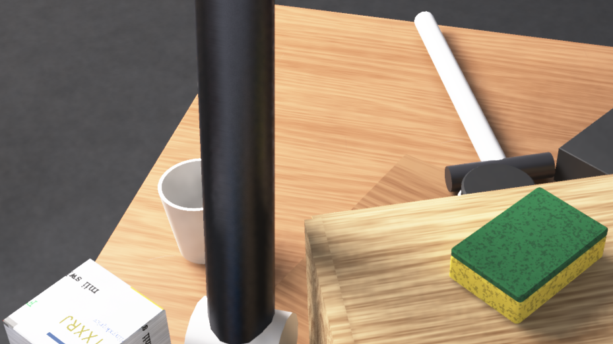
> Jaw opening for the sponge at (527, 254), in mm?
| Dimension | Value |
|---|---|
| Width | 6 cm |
60mm.
